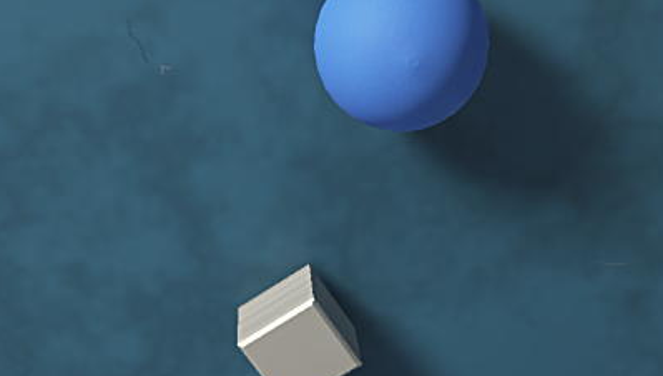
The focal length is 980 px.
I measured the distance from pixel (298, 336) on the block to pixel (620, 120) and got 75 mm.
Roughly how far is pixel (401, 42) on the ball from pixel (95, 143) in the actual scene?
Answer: 66 mm
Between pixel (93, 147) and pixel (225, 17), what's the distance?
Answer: 35 mm
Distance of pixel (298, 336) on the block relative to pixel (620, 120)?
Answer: 75 mm
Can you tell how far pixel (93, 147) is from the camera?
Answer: 187 mm
